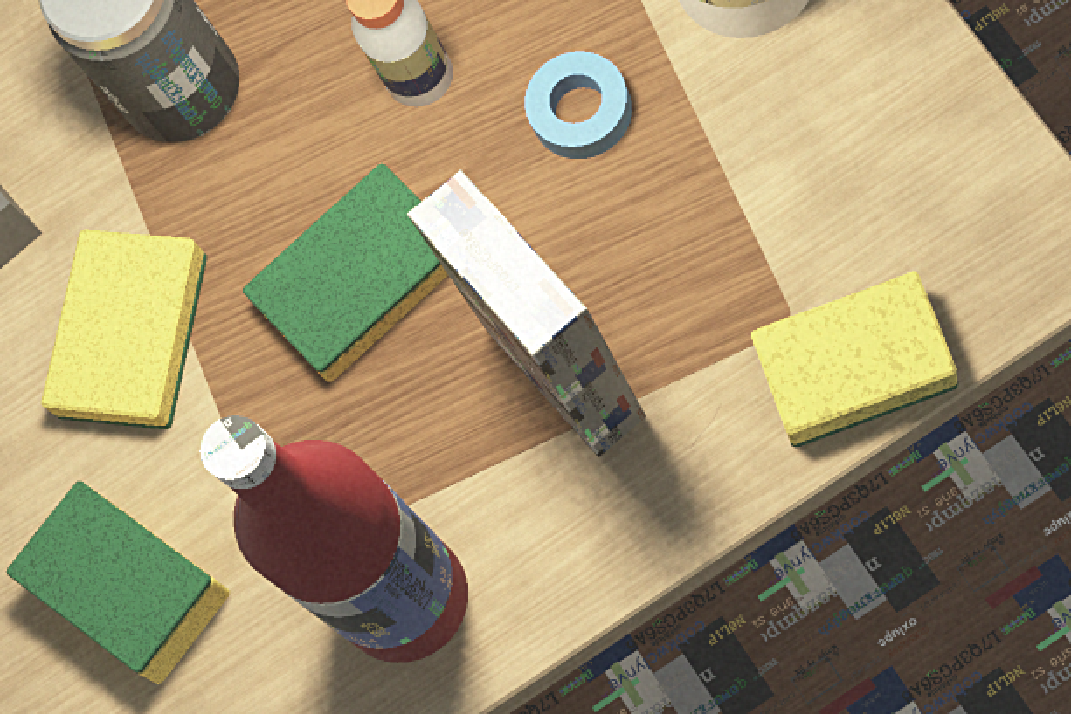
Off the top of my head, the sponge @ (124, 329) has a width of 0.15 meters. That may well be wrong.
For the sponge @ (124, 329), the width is 0.08 meters.
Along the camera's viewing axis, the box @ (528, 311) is 1.24 meters out.
